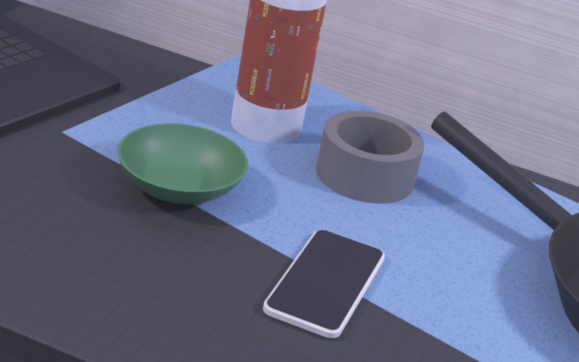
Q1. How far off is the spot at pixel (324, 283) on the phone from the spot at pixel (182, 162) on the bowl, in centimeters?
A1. Close to 22.1 centimeters.

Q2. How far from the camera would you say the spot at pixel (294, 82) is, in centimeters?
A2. Somewhere near 119.1 centimeters.

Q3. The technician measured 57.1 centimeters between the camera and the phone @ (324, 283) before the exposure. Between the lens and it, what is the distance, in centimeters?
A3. Based on your figure, 57.1 centimeters.

